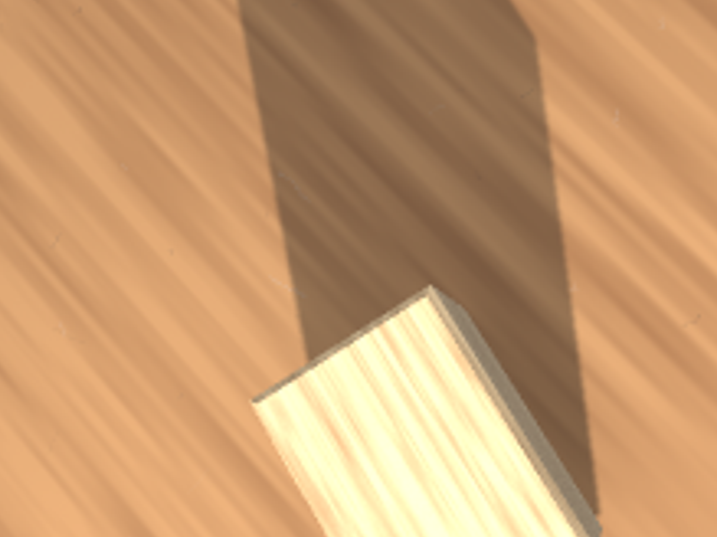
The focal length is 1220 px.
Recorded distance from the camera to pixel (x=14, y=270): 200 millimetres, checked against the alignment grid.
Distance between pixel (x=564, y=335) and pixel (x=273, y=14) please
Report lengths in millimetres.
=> 68 mm
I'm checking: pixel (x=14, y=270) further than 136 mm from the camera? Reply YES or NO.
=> YES
